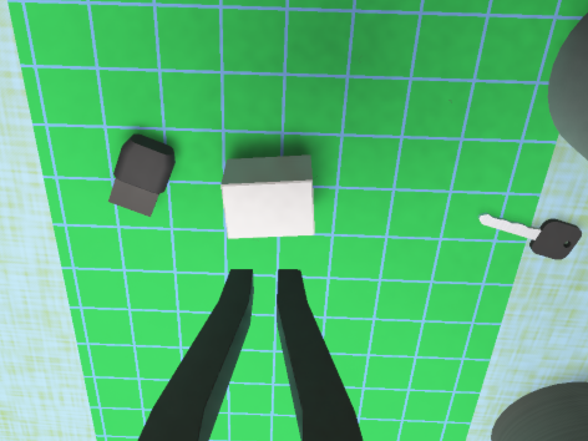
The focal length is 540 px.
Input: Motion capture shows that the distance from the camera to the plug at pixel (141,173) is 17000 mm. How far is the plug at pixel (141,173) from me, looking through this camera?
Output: I think there's been a mix-up: it looks like 251 mm, not 17000 mm.
